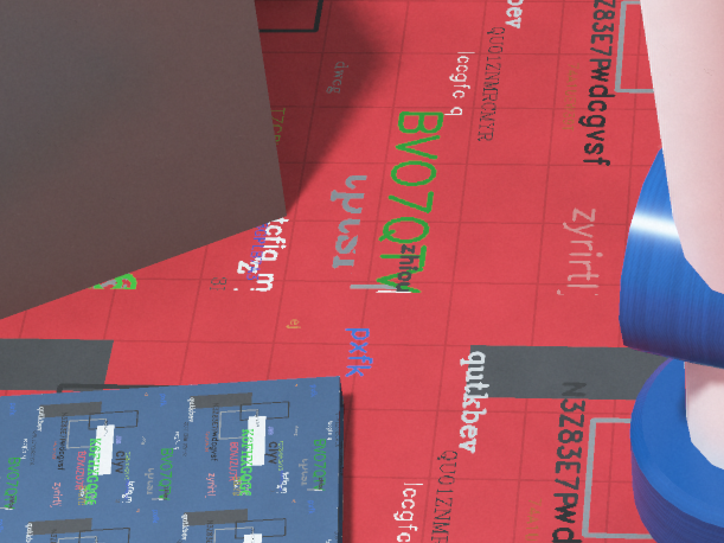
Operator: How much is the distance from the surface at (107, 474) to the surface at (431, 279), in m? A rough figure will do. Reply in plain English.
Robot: Straight line: 0.14 metres.
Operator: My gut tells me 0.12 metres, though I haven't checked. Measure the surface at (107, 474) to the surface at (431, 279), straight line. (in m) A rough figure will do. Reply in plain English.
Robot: It comes to 0.14 metres.
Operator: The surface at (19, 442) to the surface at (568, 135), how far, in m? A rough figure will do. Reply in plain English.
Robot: Around 0.24 metres, point to point.
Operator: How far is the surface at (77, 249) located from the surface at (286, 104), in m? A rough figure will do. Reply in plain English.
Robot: About 0.11 metres, straight-line.
